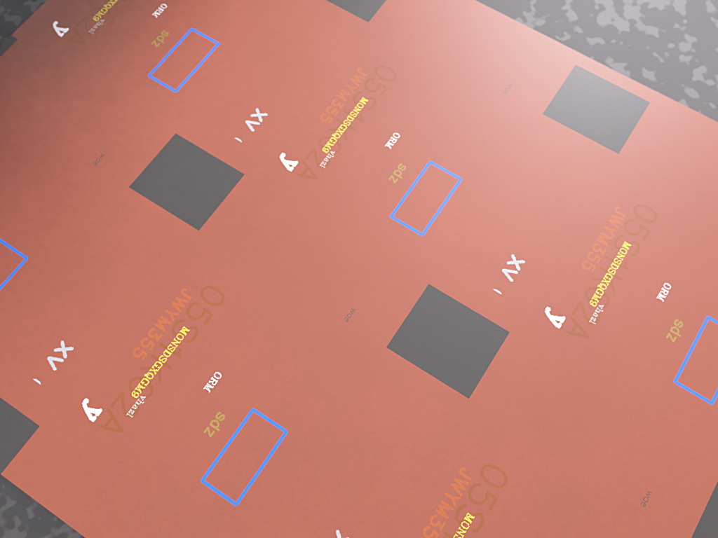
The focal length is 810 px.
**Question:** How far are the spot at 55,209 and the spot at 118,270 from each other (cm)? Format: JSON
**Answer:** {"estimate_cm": 2.4}

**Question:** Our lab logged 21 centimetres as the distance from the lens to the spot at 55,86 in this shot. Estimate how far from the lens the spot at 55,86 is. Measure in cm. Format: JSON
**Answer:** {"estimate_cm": 21}

